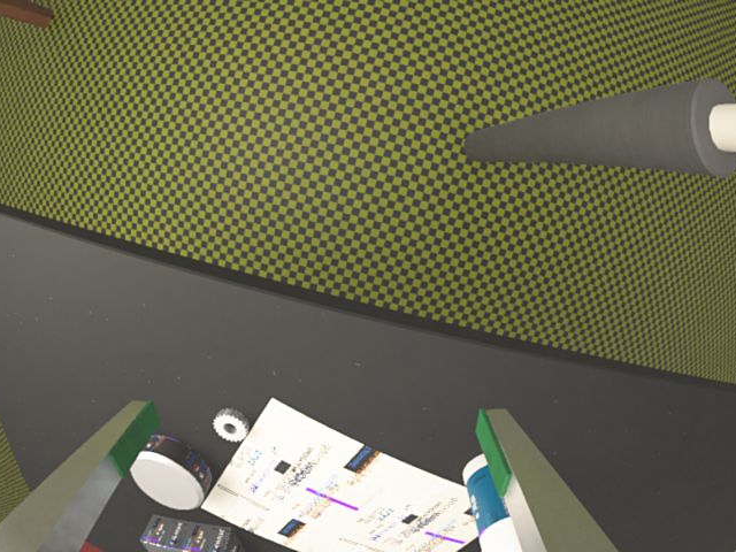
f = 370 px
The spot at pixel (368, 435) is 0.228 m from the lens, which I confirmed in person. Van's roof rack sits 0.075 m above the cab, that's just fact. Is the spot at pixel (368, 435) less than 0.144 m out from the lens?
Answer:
nope
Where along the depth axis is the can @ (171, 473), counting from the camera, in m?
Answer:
0.212
